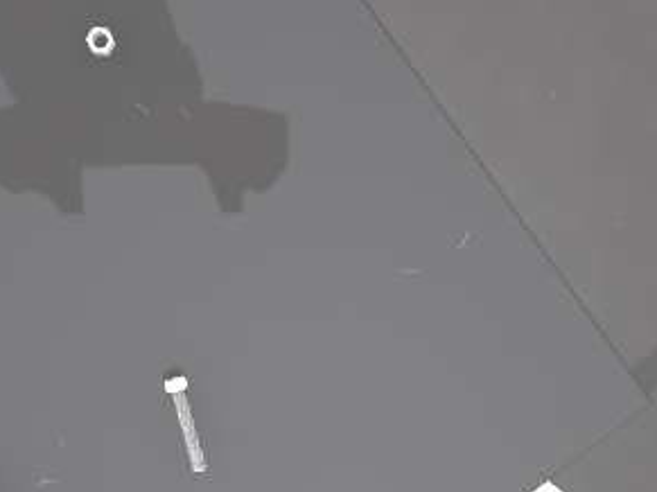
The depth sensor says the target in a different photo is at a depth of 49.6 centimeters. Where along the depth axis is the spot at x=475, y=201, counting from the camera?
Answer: About 41.6 centimeters.
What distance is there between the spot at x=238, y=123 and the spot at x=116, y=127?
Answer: About 6.8 centimeters.
